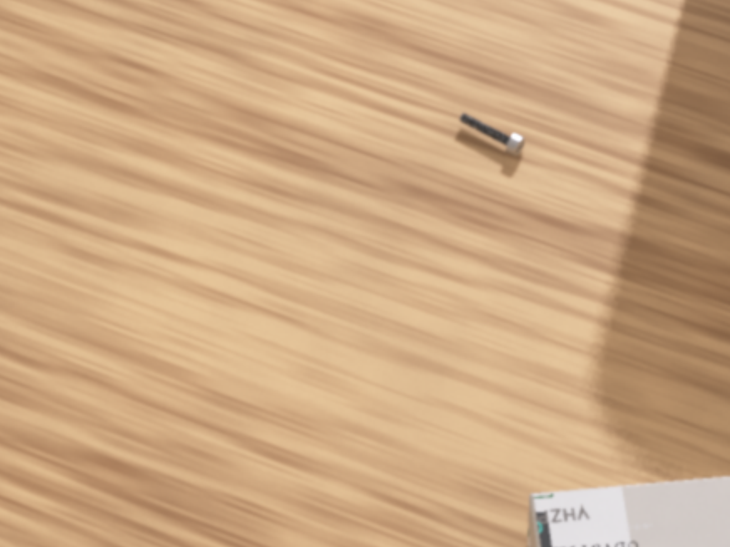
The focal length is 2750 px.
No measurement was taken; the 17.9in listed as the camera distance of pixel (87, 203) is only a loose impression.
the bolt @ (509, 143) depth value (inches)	29.4
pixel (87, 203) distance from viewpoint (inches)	29.3
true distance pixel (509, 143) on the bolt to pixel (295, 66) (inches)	2.7
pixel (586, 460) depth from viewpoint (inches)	27.3
